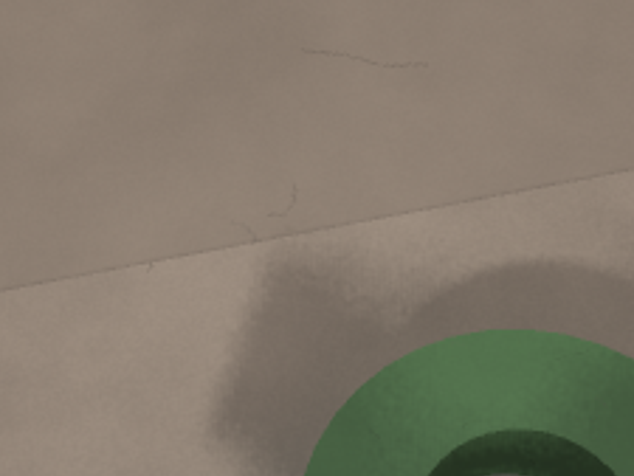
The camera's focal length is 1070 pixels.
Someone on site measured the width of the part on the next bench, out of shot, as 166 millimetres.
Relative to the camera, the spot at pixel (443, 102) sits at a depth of 216 millimetres.
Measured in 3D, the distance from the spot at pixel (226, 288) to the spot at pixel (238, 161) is 29 millimetres.
